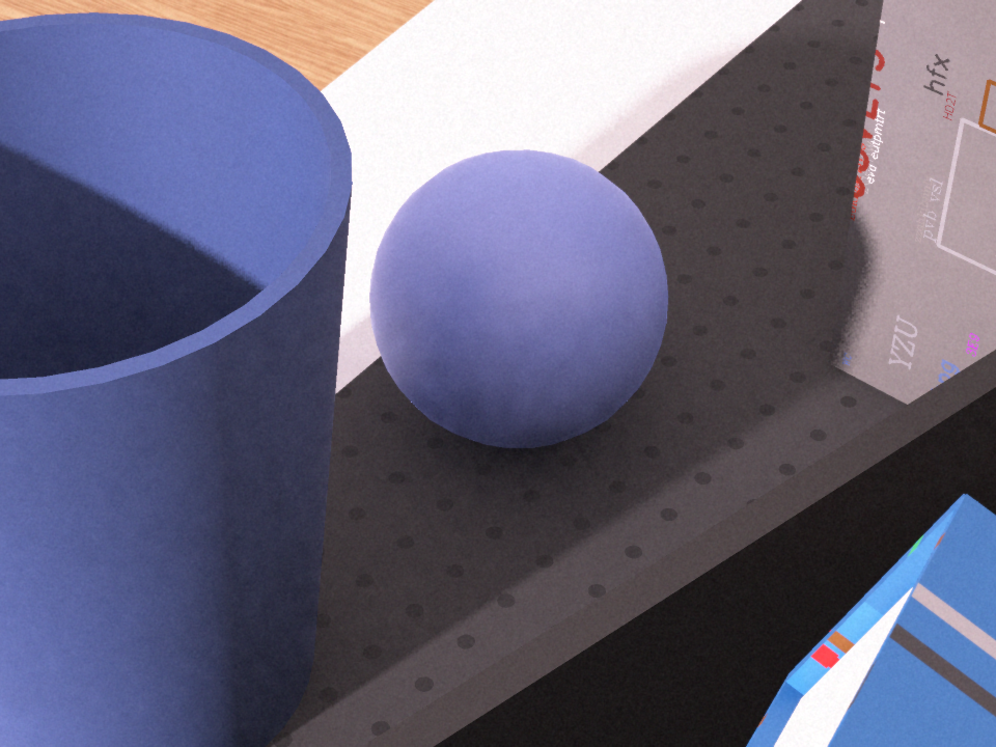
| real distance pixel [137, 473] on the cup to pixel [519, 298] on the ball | 0.102m |
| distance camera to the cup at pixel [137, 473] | 0.257m |
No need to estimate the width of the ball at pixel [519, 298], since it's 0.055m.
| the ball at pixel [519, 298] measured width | 0.055m |
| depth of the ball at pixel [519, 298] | 0.342m |
